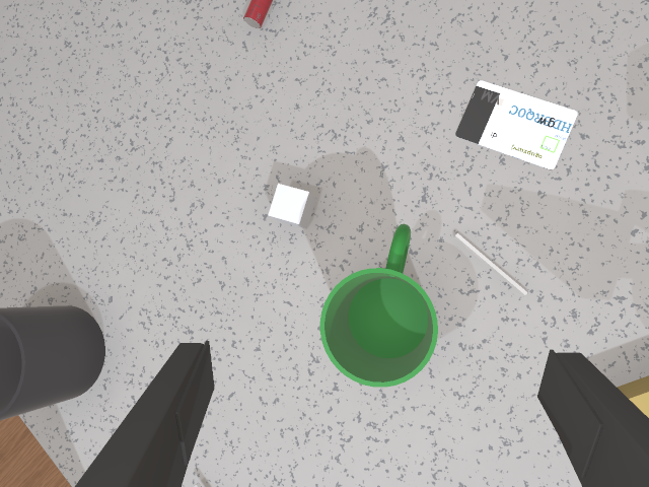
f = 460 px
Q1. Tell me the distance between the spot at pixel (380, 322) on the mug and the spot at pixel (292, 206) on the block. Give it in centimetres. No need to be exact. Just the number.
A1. 12

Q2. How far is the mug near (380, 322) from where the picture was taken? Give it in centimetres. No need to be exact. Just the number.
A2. 39

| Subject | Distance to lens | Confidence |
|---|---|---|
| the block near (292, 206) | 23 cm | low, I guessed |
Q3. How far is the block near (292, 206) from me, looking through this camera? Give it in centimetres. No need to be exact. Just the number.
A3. 39

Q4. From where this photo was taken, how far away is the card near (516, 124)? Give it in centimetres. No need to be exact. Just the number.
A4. 39

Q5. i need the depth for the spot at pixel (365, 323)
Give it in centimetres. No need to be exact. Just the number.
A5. 39

